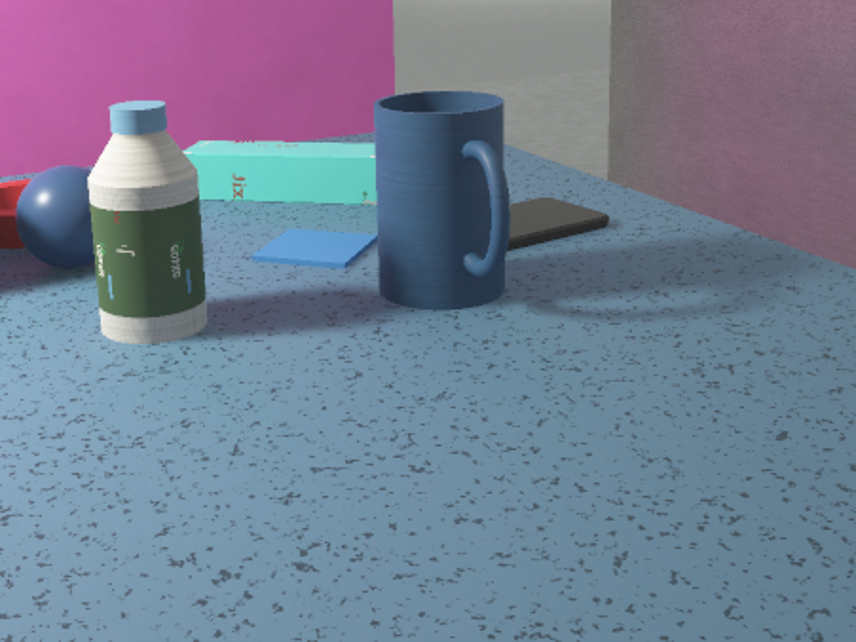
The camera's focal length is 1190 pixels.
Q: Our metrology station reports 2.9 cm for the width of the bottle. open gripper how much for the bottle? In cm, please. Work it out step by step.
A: True size = 2.9 cm (your figure)
Answer: 2.9 cm
